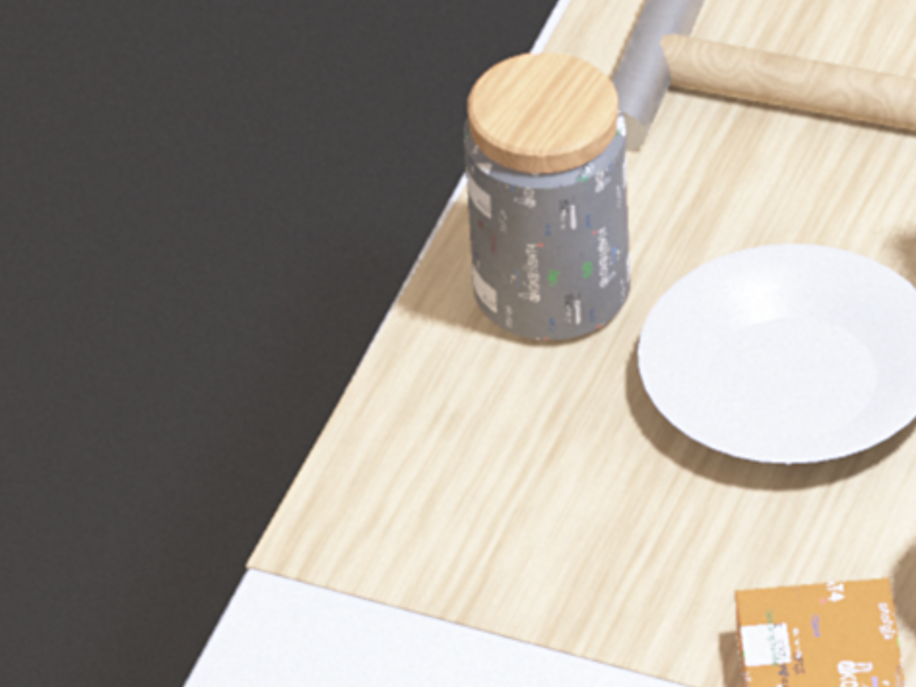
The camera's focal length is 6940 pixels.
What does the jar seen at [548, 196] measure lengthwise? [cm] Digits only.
14
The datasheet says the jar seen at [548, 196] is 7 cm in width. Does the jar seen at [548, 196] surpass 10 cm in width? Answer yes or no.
no
